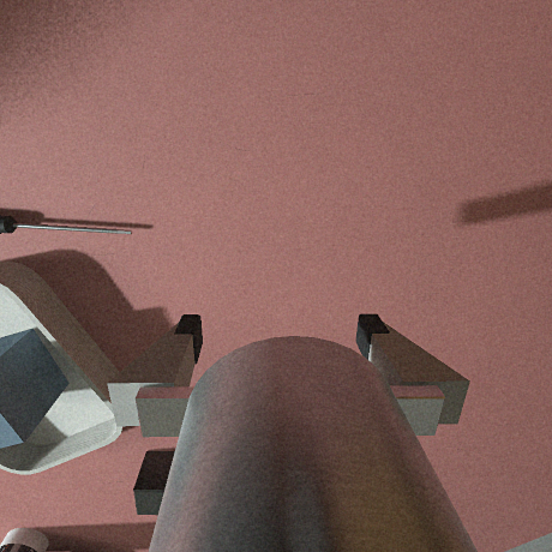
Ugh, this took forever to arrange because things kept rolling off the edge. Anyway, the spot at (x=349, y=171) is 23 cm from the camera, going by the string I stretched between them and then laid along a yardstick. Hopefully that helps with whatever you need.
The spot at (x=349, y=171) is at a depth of 23 cm.
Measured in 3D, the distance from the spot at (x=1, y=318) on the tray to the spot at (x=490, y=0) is 42 cm.
